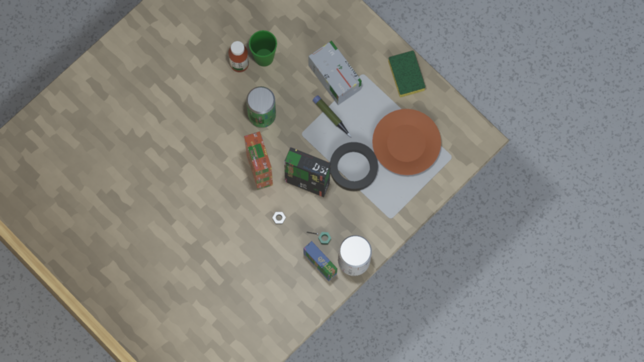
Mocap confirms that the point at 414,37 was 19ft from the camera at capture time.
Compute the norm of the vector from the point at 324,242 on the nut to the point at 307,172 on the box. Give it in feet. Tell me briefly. 1ft
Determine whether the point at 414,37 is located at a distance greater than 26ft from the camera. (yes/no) no
